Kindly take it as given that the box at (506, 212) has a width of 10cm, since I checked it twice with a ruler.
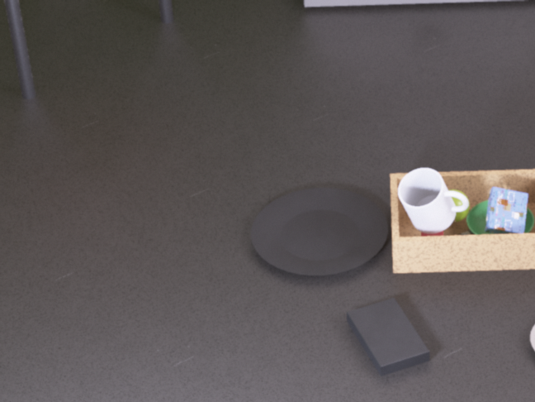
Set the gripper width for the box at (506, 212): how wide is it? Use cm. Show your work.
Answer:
Real size = 10.0 cm, as given
So the width is 10.0 cm.
